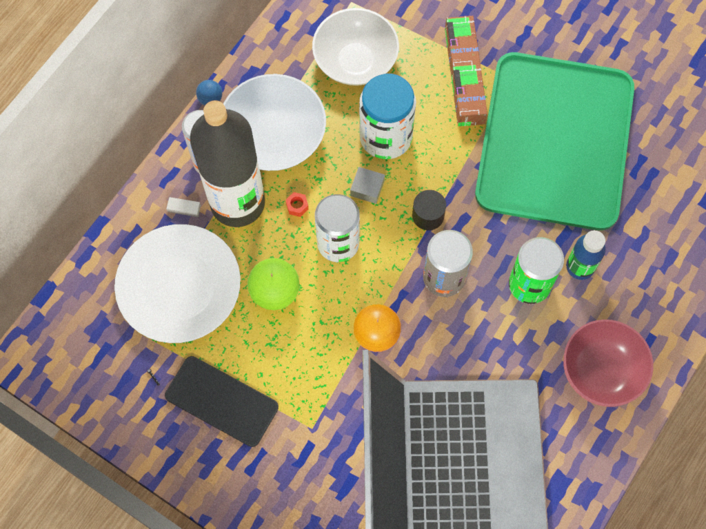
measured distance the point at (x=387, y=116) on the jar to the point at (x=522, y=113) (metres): 0.27
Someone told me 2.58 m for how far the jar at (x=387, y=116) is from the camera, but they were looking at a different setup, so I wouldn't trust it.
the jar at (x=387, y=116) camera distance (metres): 1.72
